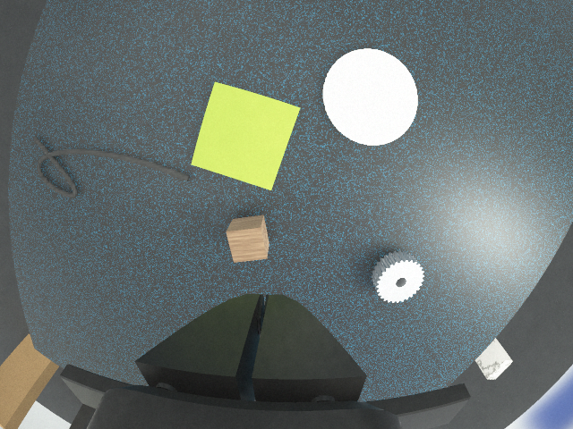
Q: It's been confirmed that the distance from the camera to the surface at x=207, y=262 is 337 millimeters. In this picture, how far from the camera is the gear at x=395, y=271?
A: It's 311 millimeters away.
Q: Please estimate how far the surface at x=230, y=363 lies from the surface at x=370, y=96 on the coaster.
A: Straight line: 277 millimeters.
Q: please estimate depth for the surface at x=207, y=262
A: It's 337 millimeters.
